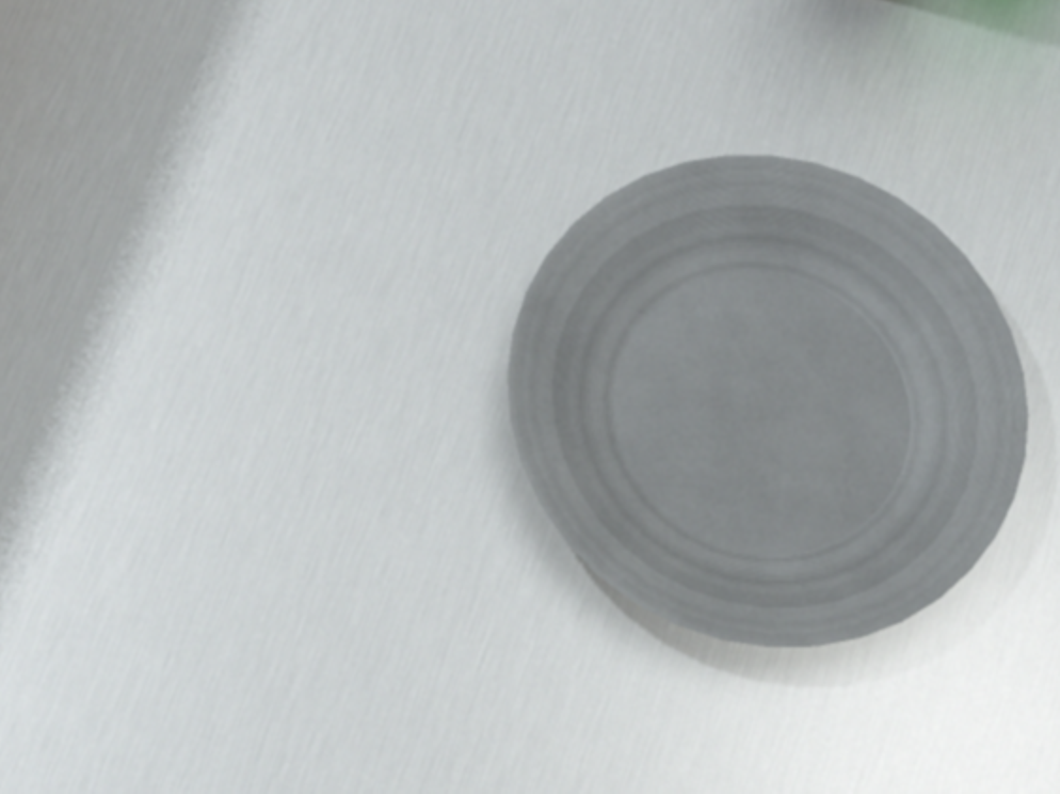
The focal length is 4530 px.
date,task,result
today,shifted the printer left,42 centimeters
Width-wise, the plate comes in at 25 centimeters.
